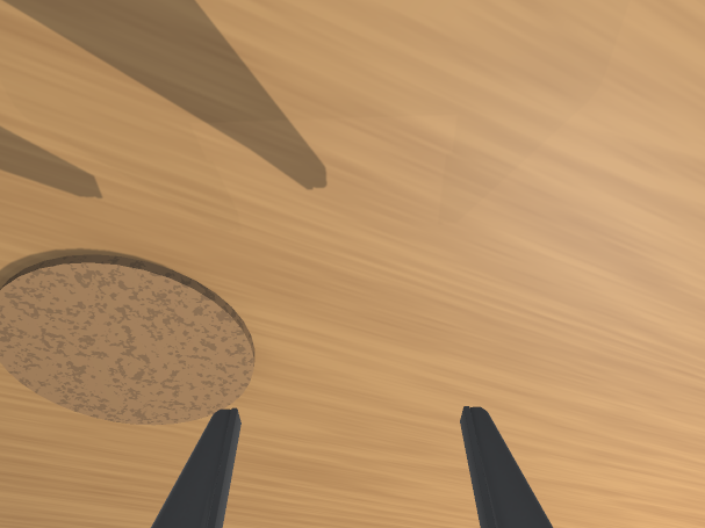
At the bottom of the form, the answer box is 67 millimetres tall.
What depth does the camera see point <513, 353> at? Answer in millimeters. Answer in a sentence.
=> Its depth is about 196 millimetres.
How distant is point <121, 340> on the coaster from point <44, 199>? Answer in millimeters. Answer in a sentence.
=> I get 58 millimetres.
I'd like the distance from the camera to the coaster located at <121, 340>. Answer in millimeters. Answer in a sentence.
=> The camera is 175 millimetres from the coaster located at <121, 340>.
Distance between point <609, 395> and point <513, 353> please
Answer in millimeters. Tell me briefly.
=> Estimated: 59 millimetres.
